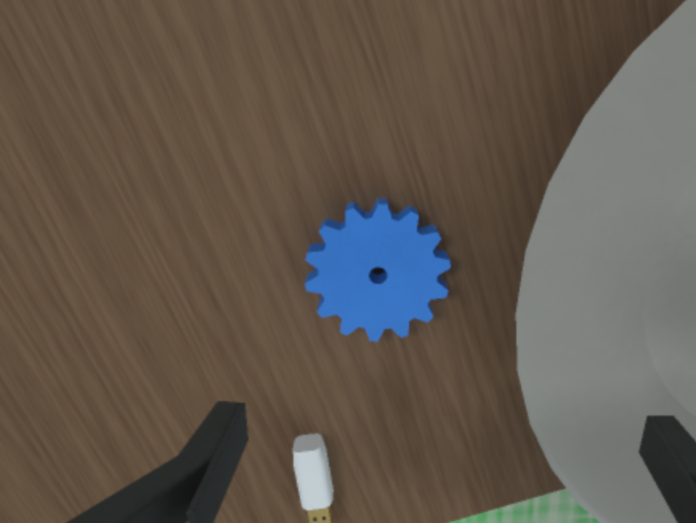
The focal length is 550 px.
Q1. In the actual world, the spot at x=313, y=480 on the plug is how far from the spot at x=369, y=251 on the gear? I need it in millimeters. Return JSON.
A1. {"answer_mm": 90}

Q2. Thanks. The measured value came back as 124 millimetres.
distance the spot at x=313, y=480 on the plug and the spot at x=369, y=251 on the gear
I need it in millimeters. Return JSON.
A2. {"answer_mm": 124}

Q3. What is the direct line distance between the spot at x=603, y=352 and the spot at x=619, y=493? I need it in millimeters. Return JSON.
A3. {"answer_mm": 76}

